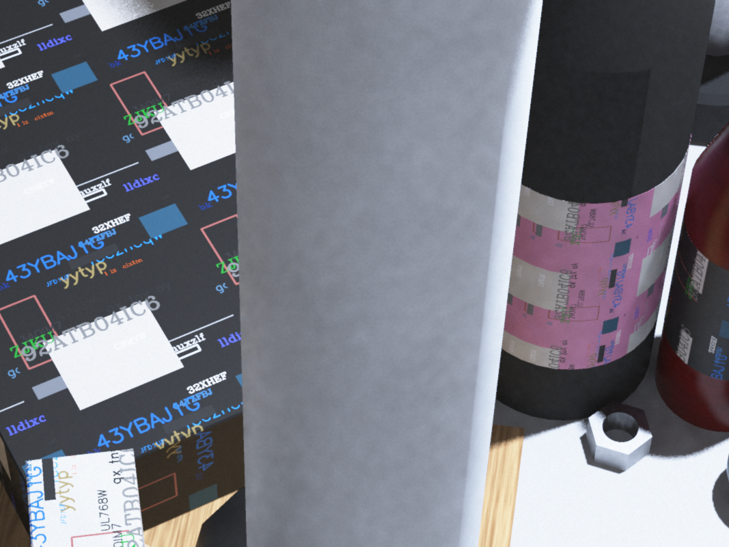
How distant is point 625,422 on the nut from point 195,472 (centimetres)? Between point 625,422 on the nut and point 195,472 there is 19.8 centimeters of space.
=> 19.8
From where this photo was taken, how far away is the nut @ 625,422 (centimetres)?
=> 106.3
